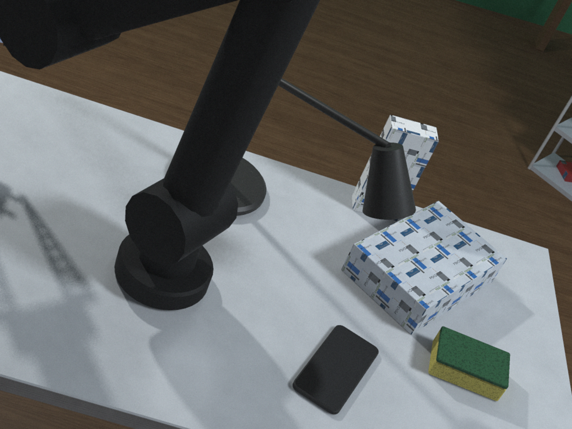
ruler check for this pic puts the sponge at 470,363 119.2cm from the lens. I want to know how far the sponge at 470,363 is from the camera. Seen from the camera, the sponge at 470,363 lies at a depth of 119.2cm.
